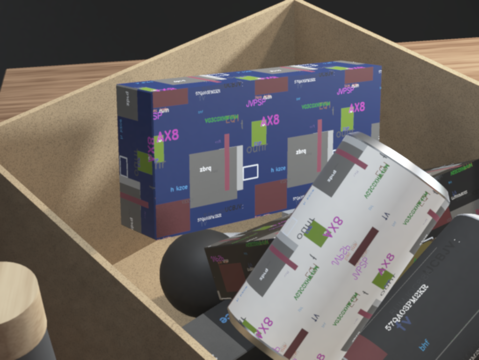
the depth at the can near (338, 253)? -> 45.6 centimetres
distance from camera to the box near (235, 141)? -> 53.9 centimetres
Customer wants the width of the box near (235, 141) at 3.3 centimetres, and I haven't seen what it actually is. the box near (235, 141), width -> 9.1 centimetres
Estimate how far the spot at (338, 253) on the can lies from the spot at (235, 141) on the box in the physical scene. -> 11.5 centimetres
